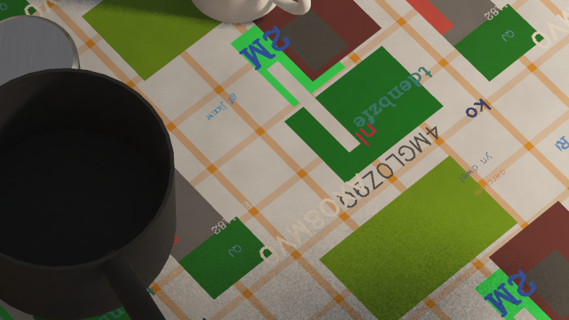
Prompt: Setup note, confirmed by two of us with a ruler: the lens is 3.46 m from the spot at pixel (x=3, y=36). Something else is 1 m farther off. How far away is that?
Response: 4.46 m.

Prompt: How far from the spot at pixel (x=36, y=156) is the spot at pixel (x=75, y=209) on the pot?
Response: 0.08 m.

